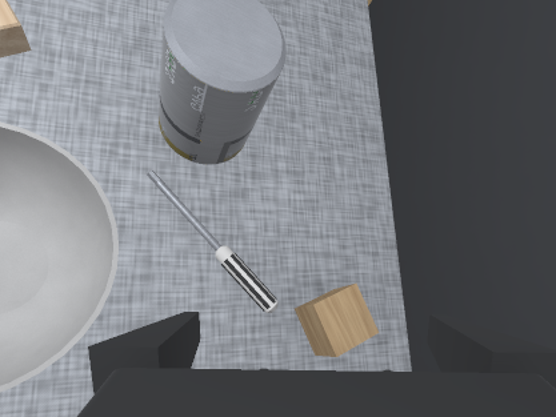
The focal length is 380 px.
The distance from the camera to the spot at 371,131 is 15.5 inches.
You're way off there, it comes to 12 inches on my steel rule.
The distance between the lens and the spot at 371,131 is 12 inches.
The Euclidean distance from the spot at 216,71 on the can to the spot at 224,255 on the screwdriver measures 4 inches.
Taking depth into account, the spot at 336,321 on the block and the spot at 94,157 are 6.7 inches apart.
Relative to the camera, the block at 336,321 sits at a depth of 8.4 inches.
